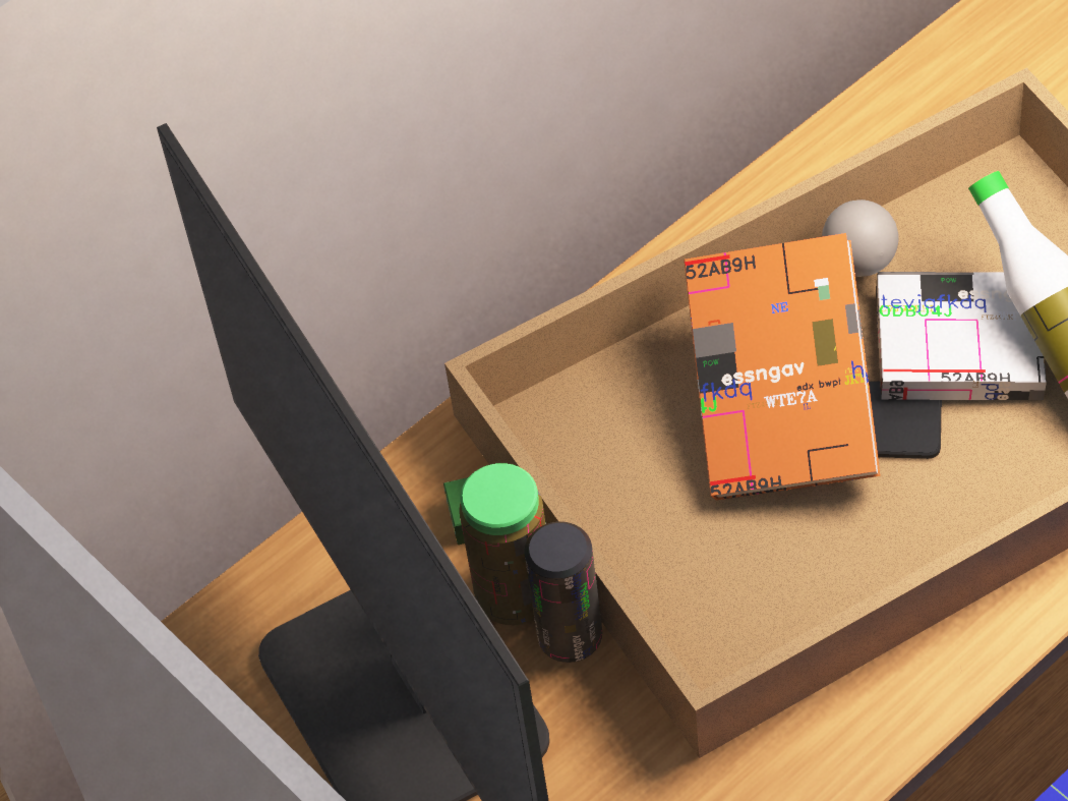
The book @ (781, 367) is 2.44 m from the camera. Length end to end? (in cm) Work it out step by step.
Depth: about 244.0 cm (your figure)
Edges: (765, 246), (795, 487)
Span in the image = sqrt((795 - 765)^2 + (487 - 246)^2) = 243 px
Focal length: about 2930 px
Actual span = depth * span in the image / focal length = 244.0 * 243 / 2930 = 20.2 cm
